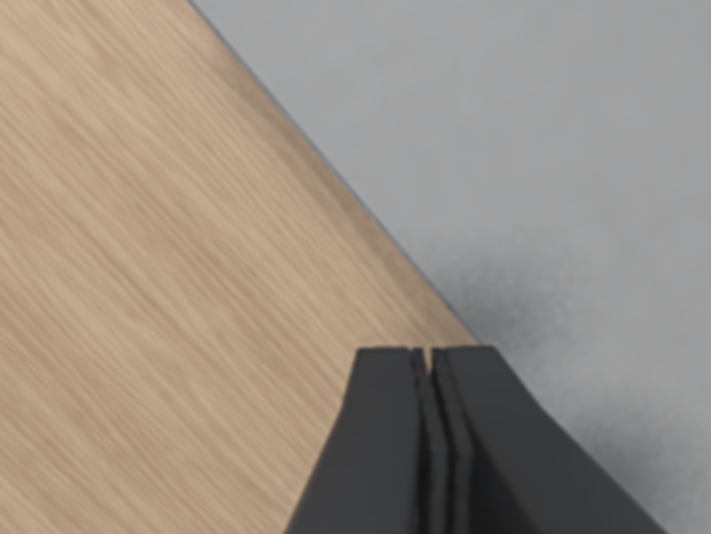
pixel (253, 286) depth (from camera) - 108.5 centimetres
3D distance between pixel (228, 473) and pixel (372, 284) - 39 centimetres
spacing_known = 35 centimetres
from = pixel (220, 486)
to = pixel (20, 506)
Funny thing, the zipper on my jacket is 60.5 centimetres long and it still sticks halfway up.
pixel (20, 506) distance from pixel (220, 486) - 35 centimetres
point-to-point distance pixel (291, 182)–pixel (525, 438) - 97.6 centimetres
